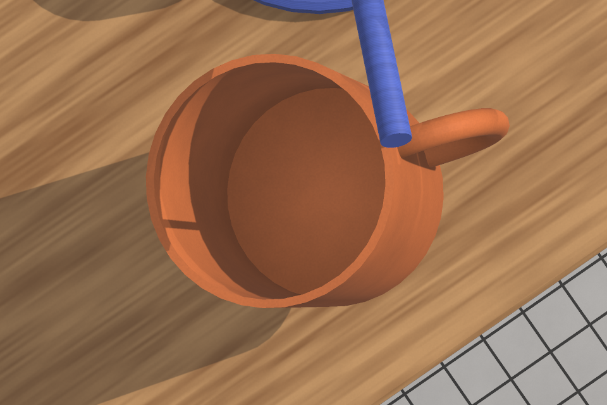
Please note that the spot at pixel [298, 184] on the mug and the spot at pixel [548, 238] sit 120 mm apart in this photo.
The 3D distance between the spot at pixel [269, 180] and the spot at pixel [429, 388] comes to 1014 mm.
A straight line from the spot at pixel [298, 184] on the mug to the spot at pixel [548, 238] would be 120 mm long.
